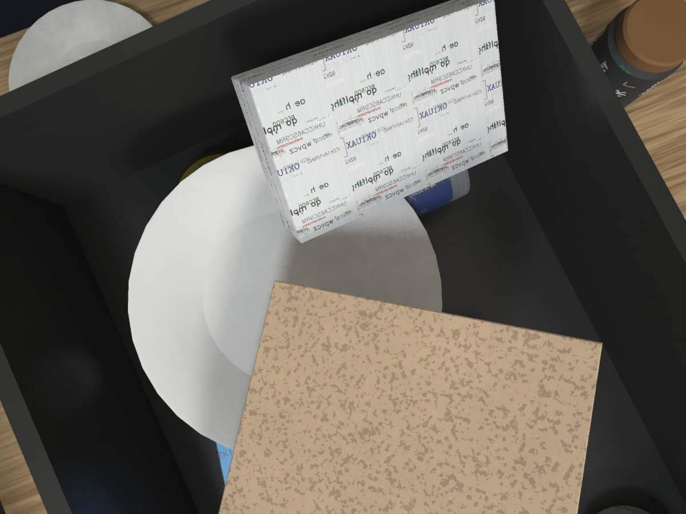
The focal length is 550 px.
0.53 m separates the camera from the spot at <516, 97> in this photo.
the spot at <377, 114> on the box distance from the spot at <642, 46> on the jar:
0.277 m
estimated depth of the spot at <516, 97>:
0.53 m
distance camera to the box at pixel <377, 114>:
0.42 m
